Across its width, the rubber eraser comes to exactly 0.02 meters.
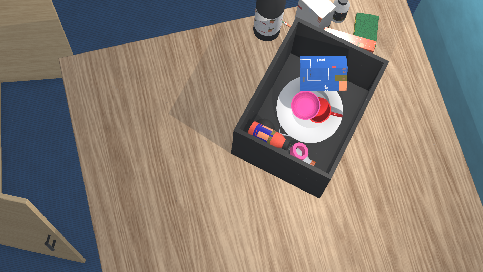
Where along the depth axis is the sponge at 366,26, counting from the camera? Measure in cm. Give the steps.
True span: about 7.4 cm
Endpoints: (354, 25), (377, 28)
Span in the image = sqrt((377 - 354)^2 + (28 - 25)^2) = 23 px
Focal length: about 750 px
Distance from the camera = focal length * true span / span in the image = 750 * 7.4 / 23 = 241.3 cm
